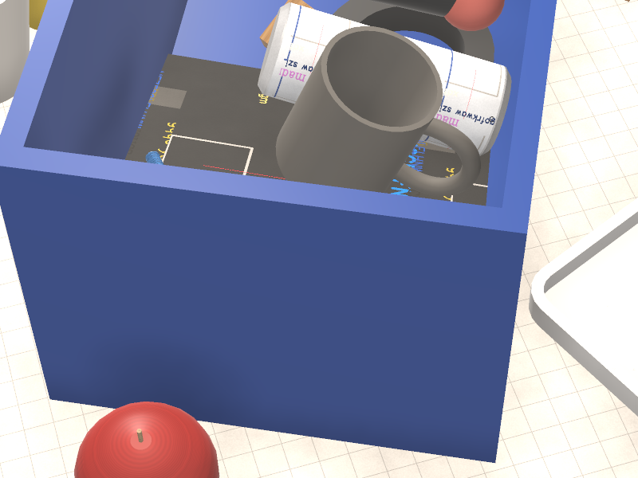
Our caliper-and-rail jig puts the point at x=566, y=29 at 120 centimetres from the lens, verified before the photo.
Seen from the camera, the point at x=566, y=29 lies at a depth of 120 centimetres.
